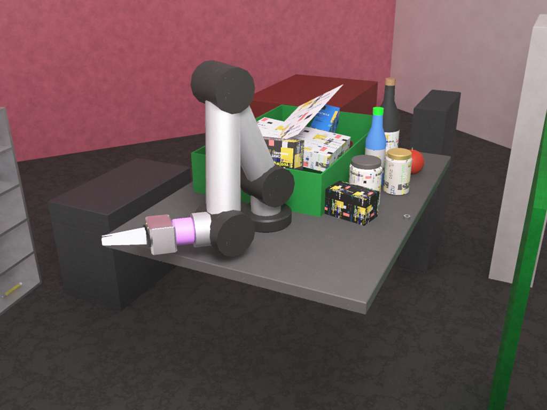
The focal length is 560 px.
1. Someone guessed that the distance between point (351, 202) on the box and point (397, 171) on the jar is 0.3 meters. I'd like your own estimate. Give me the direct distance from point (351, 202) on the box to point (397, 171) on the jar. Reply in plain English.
About 0.22 meters.
